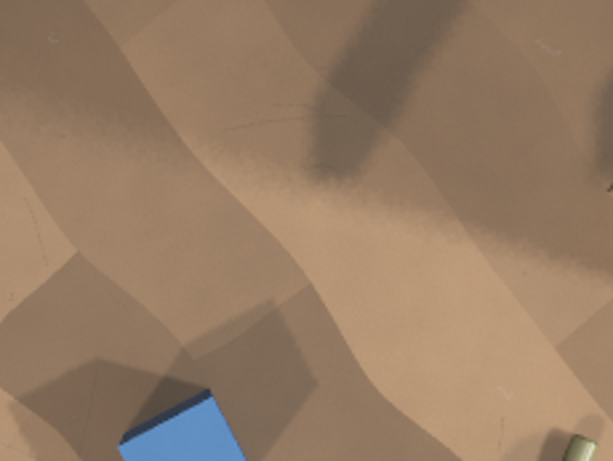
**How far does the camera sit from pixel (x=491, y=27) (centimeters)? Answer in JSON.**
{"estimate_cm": 29.6}

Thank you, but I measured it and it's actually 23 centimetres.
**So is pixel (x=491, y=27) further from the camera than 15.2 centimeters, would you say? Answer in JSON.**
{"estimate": true}

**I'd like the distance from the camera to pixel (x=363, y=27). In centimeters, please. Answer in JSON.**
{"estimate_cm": 22.6}

